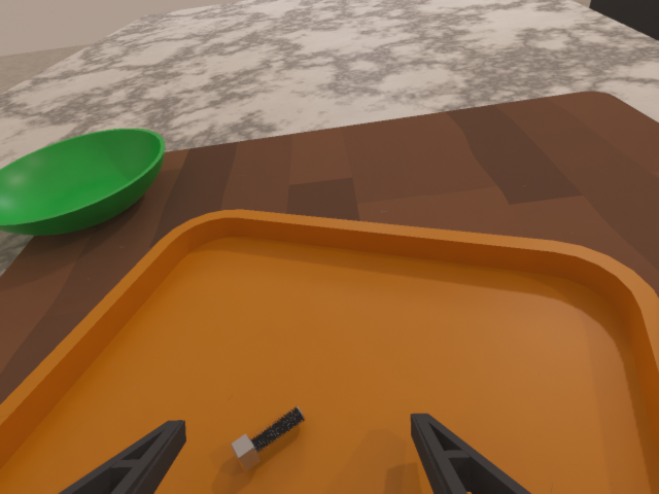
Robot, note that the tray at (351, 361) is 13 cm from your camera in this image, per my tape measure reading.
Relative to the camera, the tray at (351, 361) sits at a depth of 13 cm.
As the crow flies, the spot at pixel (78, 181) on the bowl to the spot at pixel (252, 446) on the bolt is 21.9 cm.
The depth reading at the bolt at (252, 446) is 10.7 cm.
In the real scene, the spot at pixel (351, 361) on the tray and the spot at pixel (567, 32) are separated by 39.3 cm, point to point.
